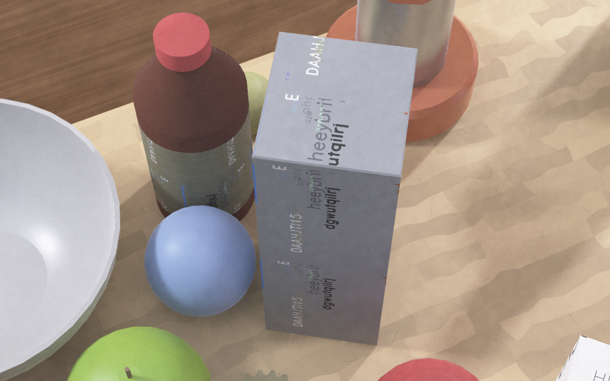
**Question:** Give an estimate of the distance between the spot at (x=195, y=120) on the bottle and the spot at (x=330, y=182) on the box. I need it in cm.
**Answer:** 12 centimetres

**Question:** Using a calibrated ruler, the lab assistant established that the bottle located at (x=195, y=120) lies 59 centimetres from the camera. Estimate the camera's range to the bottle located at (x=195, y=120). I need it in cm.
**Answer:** 59 centimetres

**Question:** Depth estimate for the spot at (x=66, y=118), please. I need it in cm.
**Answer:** 126 centimetres

